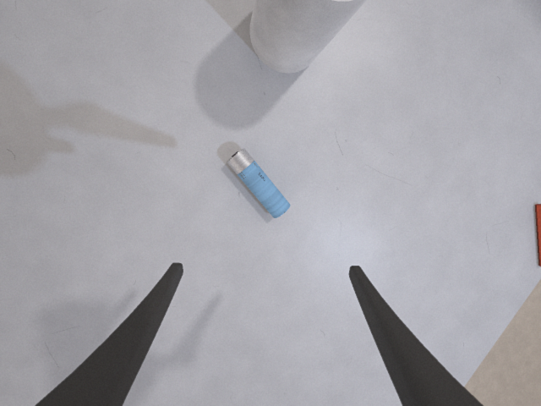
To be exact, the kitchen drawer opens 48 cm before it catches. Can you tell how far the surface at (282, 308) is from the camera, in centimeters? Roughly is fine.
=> 29 cm.
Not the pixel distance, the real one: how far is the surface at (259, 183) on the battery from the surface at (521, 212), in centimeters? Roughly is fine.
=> 33 cm.
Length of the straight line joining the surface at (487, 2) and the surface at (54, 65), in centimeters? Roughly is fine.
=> 42 cm.
